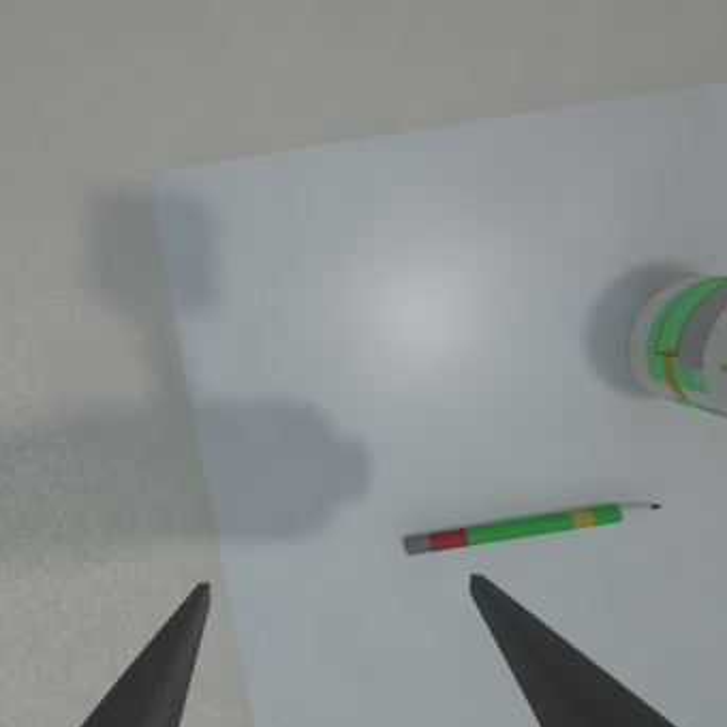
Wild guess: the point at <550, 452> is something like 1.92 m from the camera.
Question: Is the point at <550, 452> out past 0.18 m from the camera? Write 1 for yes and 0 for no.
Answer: 1

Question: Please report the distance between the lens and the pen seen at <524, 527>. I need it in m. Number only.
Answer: 0.26

